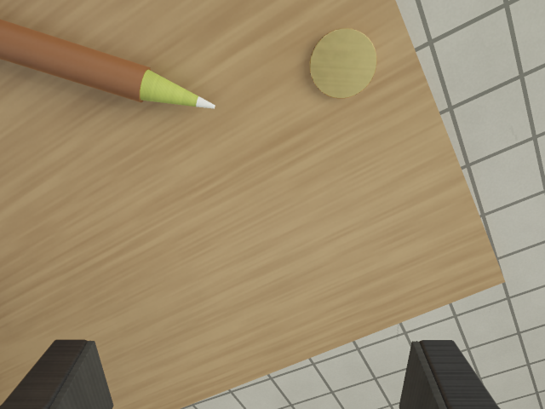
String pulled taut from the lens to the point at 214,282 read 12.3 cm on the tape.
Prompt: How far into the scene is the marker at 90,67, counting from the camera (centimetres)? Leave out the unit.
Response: 8.5

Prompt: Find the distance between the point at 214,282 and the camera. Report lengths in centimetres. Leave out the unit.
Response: 12.3

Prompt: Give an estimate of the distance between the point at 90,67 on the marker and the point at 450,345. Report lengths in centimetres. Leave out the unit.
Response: 8.8

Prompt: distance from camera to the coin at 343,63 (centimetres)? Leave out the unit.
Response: 9.1

